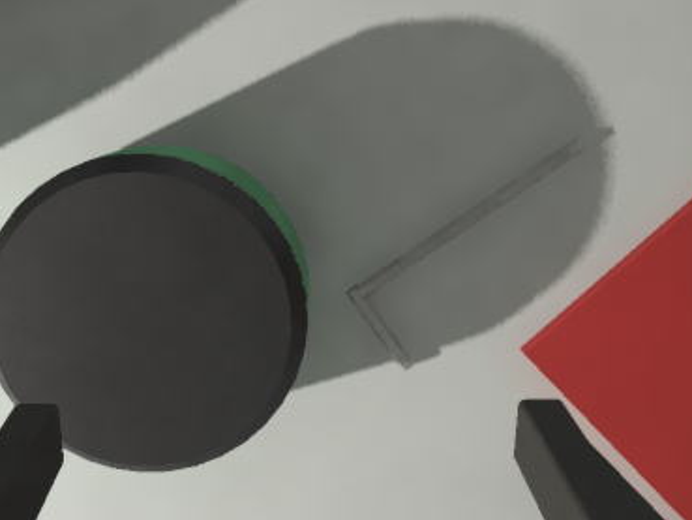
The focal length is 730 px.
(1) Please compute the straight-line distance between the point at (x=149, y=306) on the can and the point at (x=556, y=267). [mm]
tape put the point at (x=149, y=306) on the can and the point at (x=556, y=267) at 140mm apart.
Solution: 140mm.
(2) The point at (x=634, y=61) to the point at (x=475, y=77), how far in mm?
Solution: 53mm.
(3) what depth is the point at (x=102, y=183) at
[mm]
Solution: 206mm.
